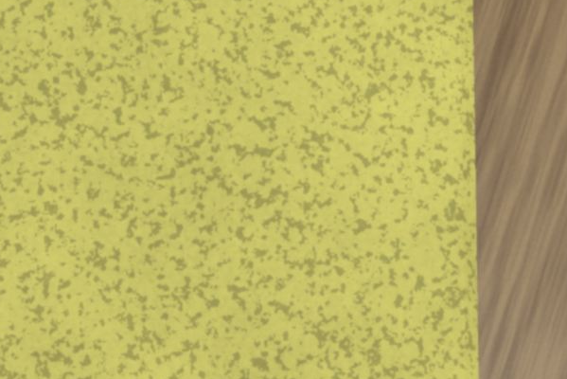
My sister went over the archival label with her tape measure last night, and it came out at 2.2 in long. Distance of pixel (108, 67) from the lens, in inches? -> 15.3
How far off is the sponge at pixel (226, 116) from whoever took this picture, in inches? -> 15.2
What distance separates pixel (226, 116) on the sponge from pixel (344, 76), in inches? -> 0.7
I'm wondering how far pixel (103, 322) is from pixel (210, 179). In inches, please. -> 1
